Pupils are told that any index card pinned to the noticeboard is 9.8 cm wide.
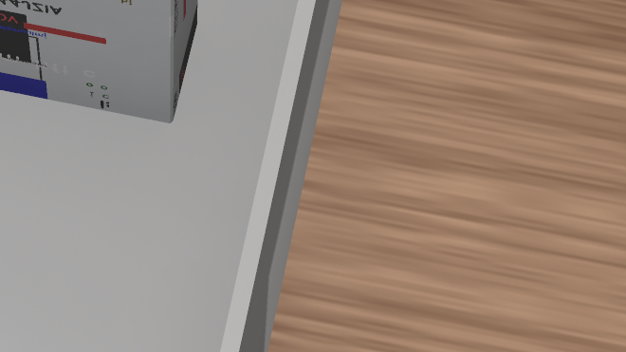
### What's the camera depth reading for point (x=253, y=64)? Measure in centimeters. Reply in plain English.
It's 72.3 centimeters away.

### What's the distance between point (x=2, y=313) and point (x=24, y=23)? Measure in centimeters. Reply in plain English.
I get 9 centimeters.

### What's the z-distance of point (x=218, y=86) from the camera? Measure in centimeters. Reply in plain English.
Looks like 71.9 centimeters.

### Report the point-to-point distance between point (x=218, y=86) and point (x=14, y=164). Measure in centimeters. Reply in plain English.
Estimated: 7.1 centimeters.

